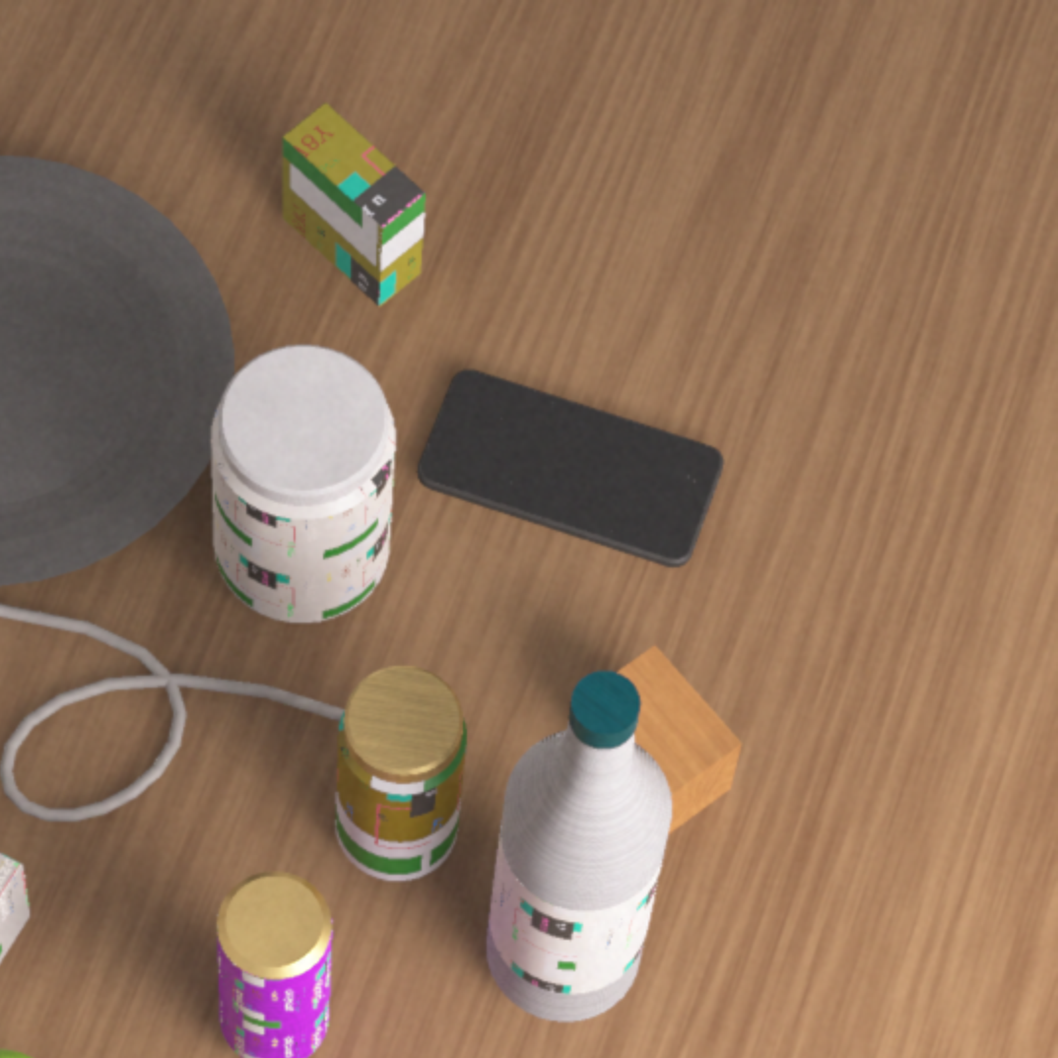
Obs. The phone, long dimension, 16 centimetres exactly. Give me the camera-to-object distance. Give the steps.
Real size ≈ 16.0 cm (given)
Opposite edges: (435, 423), (705, 511)
Size in the image = sqrt((705 - 435)^2 + (511 - 423)^2) = 284 px
Focal length ≈ 4290 px
Distance = focal length * real size / size in the image = 4290 * 16.0 / 284 = 241.7 cm
